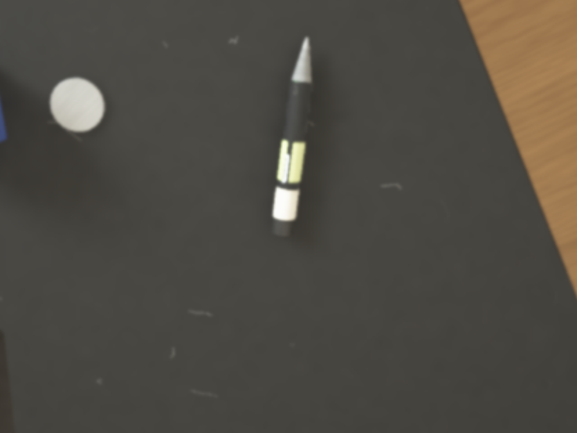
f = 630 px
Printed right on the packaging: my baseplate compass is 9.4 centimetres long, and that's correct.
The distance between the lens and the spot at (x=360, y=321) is 33 centimetres.
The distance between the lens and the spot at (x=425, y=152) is 31 centimetres.
